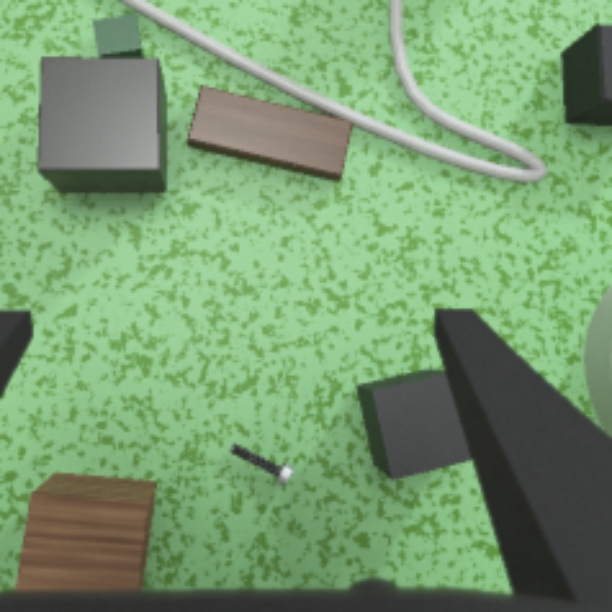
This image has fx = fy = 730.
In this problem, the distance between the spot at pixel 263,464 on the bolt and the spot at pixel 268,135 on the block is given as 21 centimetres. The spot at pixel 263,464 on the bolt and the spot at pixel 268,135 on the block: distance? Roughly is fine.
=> 21 centimetres.
